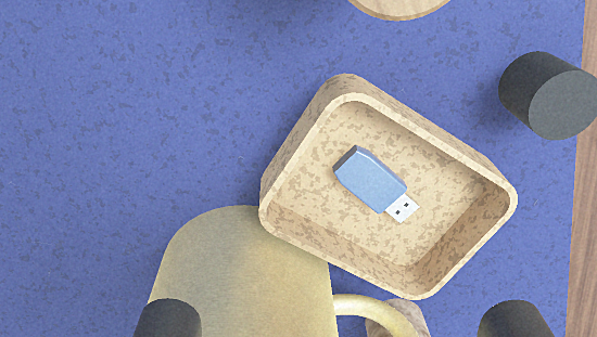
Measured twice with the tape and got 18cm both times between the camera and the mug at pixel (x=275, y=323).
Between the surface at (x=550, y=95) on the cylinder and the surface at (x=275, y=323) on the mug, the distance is 14cm.
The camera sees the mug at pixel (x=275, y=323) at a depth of 18cm.
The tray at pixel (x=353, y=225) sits 26cm from the camera.
